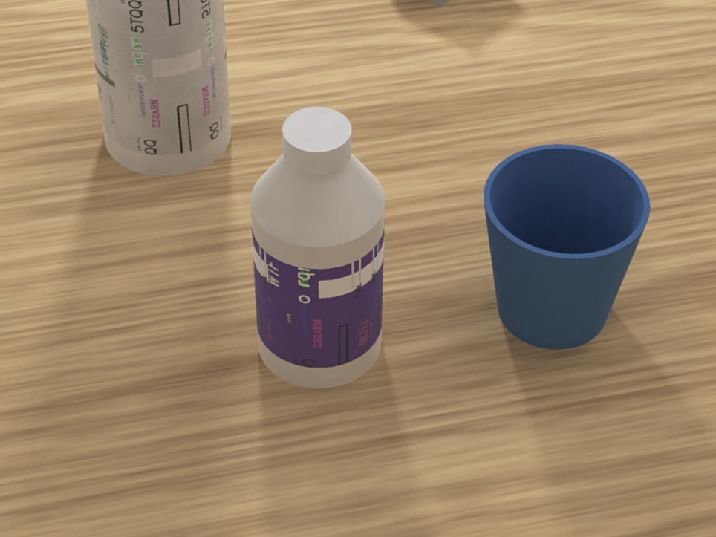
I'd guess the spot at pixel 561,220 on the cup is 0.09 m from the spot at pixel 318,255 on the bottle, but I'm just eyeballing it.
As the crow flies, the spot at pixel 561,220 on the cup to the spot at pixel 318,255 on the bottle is 0.16 m.
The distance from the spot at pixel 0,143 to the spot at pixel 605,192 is 0.34 m.
